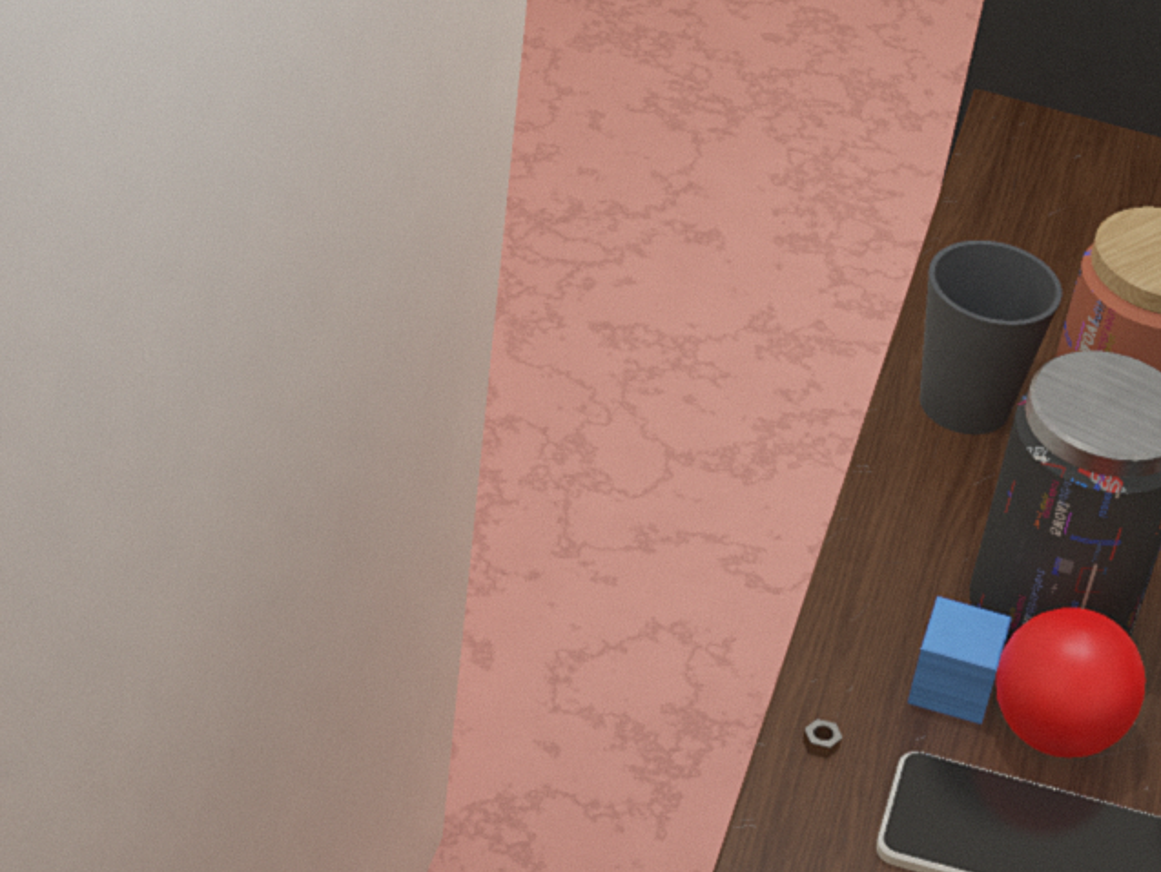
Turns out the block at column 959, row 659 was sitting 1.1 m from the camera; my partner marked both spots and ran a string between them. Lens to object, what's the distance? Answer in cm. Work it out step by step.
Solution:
Depth = 110.0 cm (as stated)
There's nothing to calculate: the depth is 110.0 cm.
